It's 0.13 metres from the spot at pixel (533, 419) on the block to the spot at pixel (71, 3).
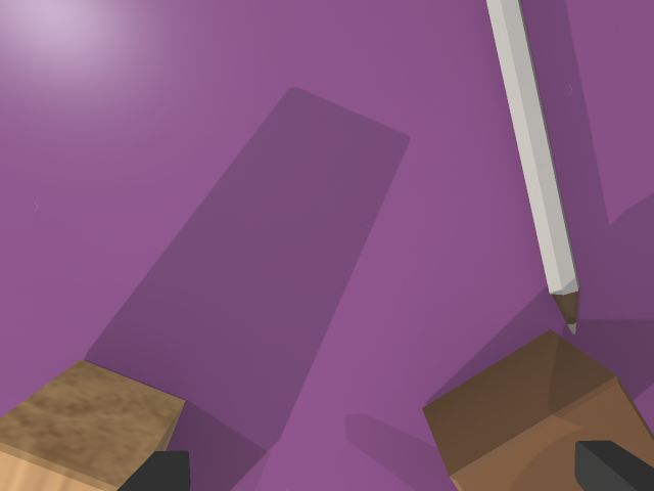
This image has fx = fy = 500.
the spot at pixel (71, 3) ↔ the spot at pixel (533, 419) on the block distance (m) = 0.13
